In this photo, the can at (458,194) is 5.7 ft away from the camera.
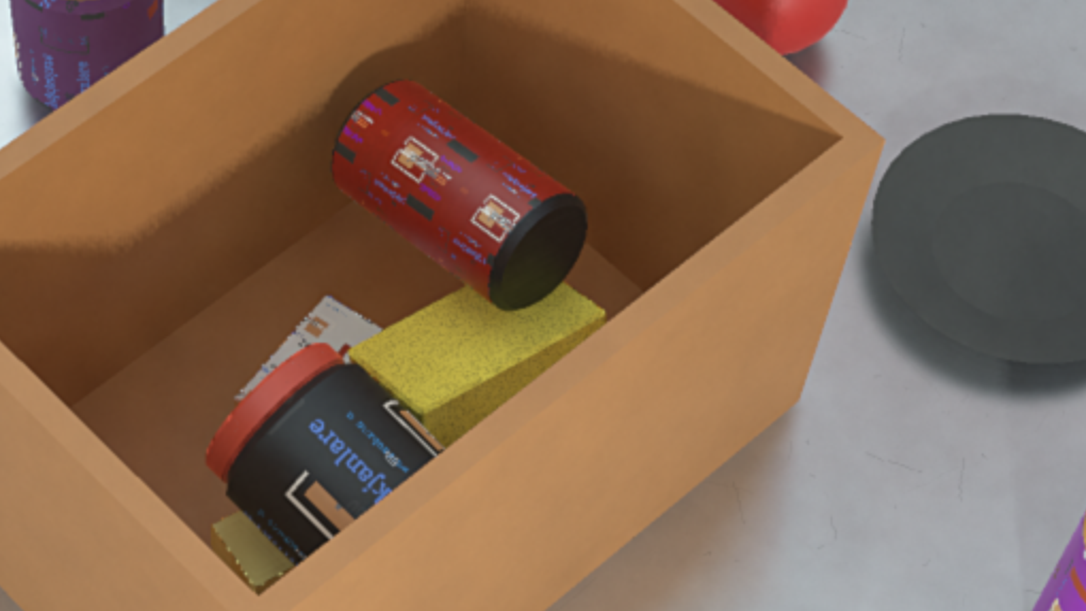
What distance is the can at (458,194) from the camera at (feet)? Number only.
5.7
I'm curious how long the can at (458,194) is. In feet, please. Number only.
0.6
